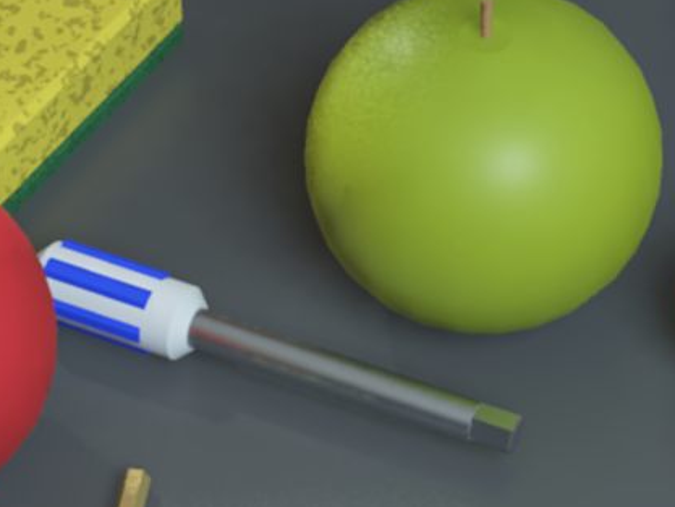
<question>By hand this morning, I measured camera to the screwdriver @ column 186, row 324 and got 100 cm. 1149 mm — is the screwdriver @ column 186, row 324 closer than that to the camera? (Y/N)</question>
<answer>Y</answer>
